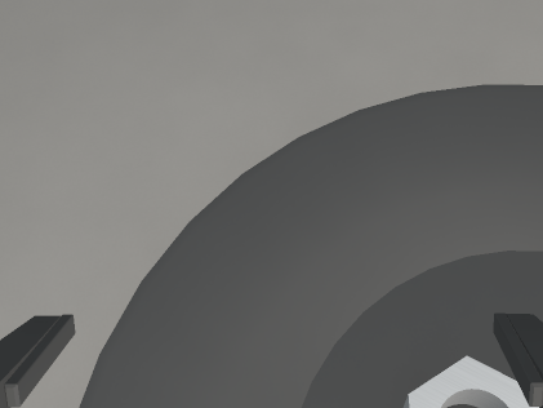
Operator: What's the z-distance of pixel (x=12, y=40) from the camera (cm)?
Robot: 26.7 centimeters.
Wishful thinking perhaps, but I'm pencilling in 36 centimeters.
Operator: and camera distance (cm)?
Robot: 26.7 centimeters.
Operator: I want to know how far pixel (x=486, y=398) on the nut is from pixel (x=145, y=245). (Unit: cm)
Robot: 11.3 centimeters.
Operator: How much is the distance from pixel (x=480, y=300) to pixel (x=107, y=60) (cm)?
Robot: 16.3 centimeters.
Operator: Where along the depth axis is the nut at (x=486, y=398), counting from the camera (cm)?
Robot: 17.1 centimeters.
